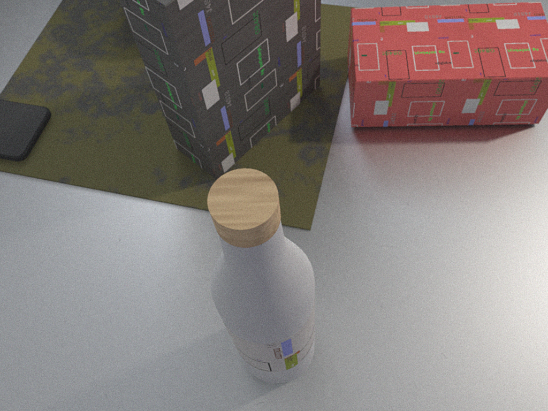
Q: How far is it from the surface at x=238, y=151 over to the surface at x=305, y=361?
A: 8.3in
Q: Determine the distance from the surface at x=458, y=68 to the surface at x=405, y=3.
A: 7.3in
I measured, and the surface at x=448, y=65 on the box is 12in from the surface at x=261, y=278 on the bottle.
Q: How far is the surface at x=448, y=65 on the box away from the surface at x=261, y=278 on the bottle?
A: 12in
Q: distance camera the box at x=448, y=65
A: 17.8in
